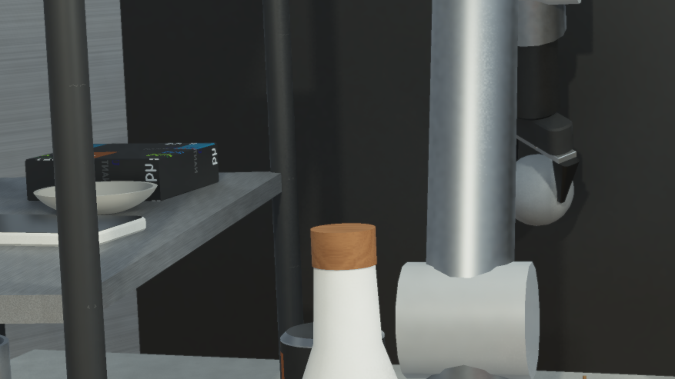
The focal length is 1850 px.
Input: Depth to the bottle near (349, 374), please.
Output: 840 millimetres
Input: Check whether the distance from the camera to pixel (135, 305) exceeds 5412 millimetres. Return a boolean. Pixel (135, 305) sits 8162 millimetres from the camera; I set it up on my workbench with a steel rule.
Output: true
